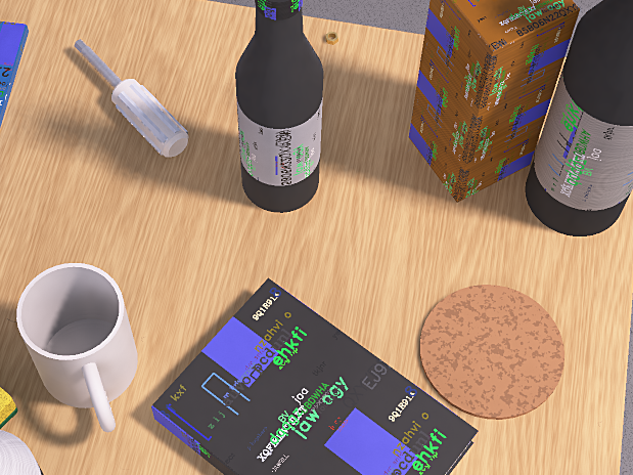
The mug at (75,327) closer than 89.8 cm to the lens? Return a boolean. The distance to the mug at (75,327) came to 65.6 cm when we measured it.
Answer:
true
